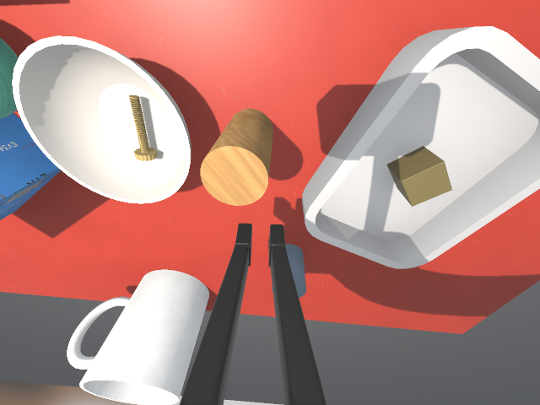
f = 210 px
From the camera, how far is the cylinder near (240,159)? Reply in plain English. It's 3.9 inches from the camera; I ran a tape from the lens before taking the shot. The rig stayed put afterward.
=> Seen from the camera, the cylinder near (240,159) lies at a depth of 3.9 inches.
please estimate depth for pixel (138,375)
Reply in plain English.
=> The distance from the camera to pixel (138,375) is 7.4 inches.
